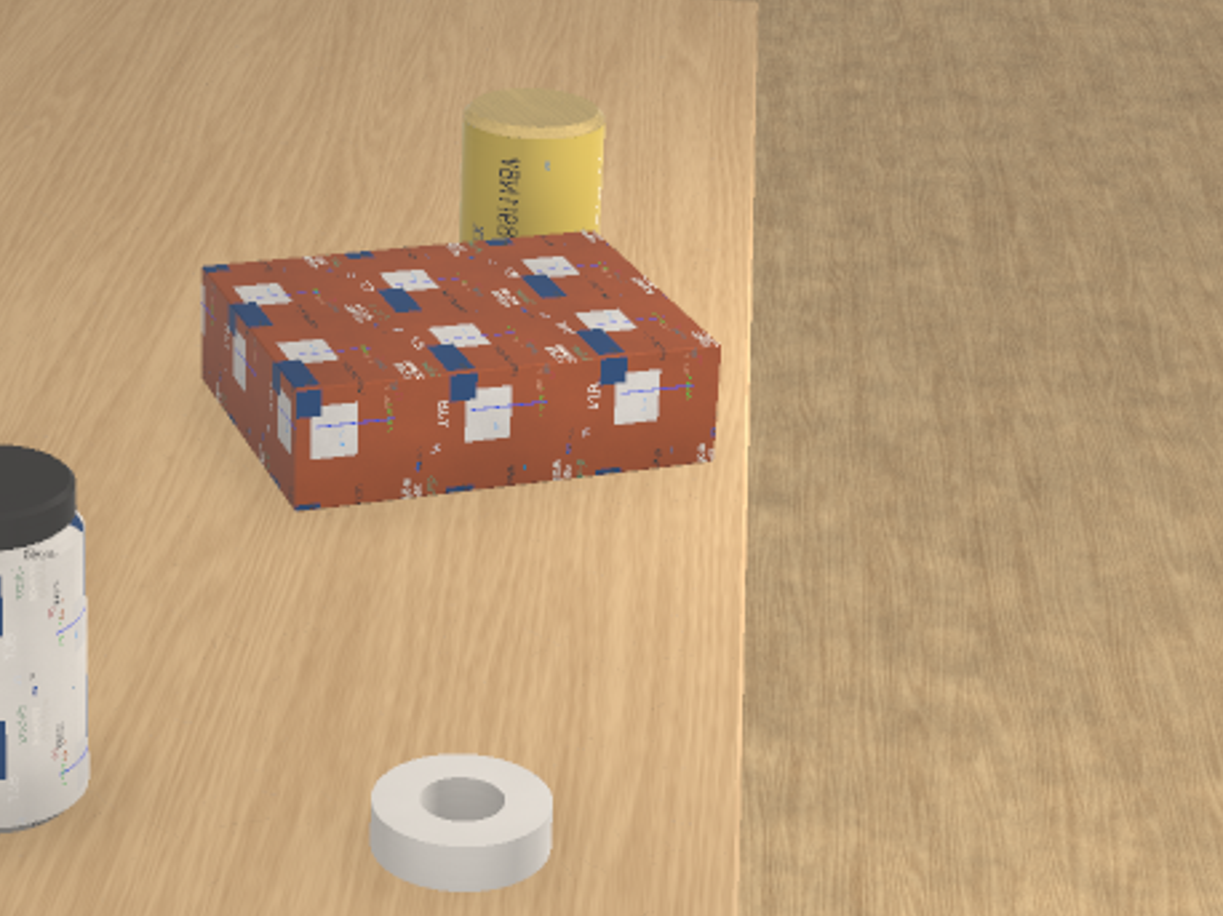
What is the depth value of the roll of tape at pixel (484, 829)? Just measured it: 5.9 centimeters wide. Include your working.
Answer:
Real span = 5.9 cm, as given
Opposite edges: (372, 822), (551, 822)
Apparent span = 551 − 372 = 179 px
Focal length ≈ 3150 px
Depth = focal length × real span ÷ apparent span = 3150 × 5.9 ÷ 179 = 103.8 cm
